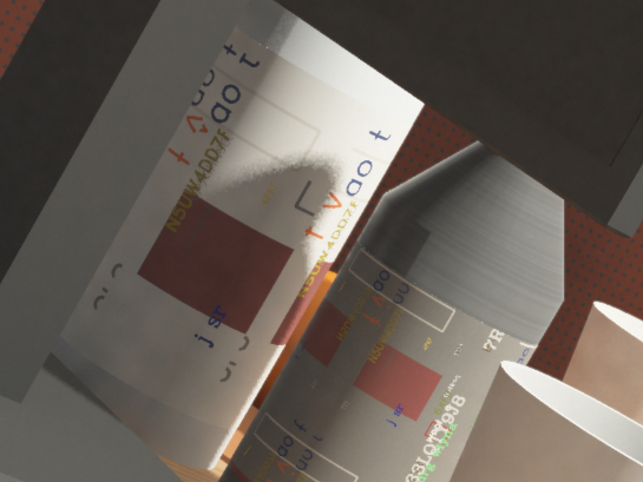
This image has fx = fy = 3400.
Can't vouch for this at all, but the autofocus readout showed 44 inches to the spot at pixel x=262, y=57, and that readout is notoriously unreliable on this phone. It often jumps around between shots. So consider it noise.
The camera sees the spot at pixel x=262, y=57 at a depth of 40.6 inches.
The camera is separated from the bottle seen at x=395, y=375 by 38.4 inches.
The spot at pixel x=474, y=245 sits 38.3 inches from the camera.
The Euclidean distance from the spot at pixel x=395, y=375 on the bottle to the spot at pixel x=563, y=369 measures 131.8 inches.
